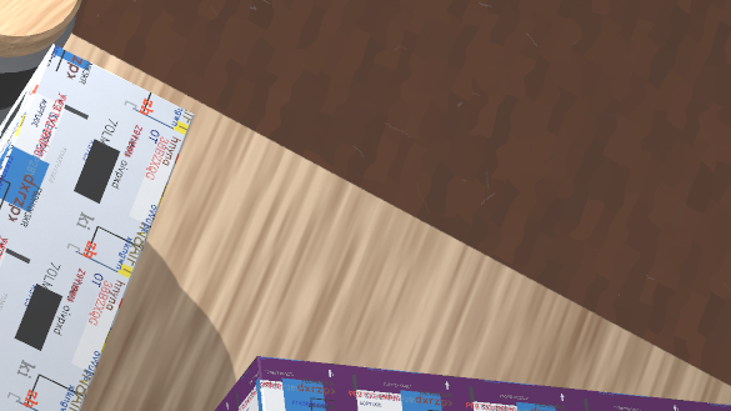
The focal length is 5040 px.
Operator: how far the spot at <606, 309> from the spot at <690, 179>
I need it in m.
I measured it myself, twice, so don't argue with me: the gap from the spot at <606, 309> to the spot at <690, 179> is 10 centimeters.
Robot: 0.1 meters
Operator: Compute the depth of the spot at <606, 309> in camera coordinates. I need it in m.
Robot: 2.48 meters
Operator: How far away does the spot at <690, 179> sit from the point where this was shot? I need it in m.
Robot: 2.55 meters
